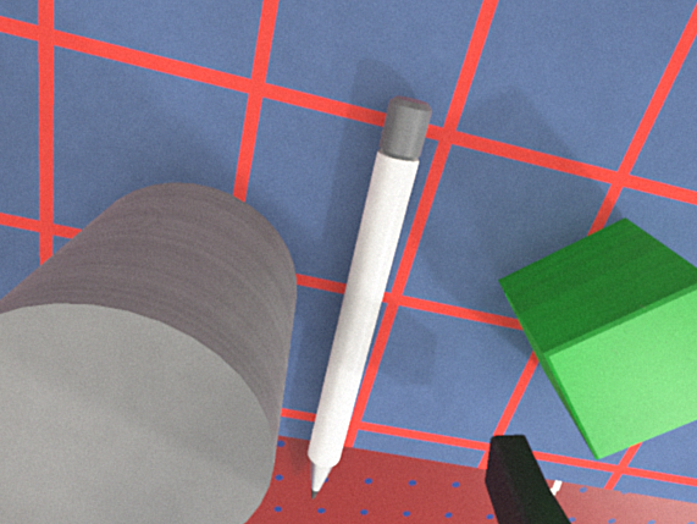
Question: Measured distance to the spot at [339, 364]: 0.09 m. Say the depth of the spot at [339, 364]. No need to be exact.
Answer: 0.09 m.

